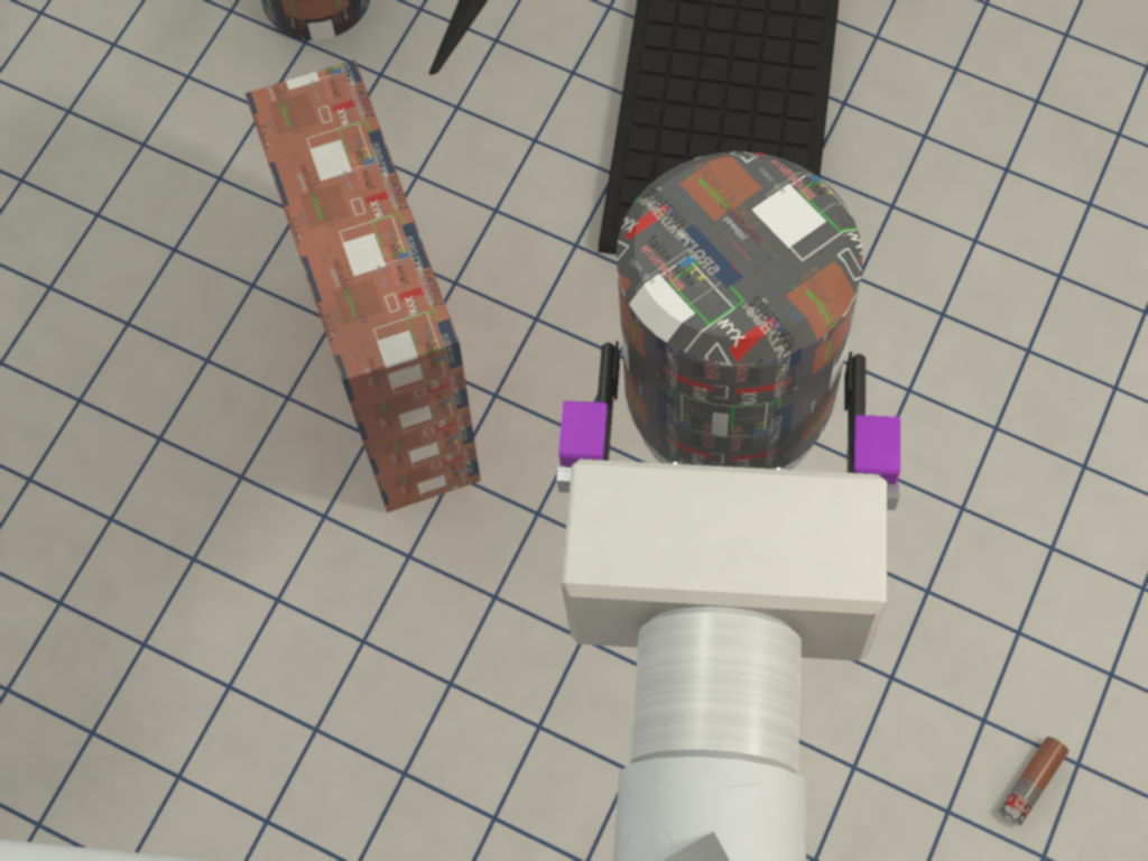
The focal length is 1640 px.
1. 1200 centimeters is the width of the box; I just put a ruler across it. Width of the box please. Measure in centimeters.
I think there's been a mix-up: it looks like 5.7 centimeters, not 1200 centimeters.
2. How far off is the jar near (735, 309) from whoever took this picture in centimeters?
52 centimeters
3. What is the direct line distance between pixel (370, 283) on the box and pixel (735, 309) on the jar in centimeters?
30.1 centimeters
